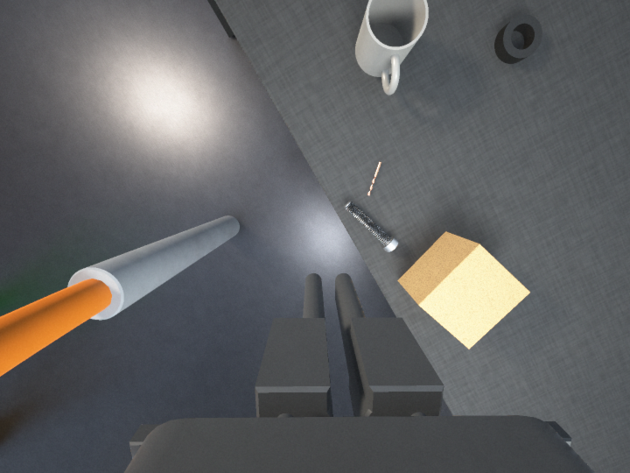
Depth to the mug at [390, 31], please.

about 389 millimetres

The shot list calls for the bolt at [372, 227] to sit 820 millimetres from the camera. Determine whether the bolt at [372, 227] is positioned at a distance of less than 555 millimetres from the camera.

yes

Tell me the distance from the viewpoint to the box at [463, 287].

about 366 millimetres

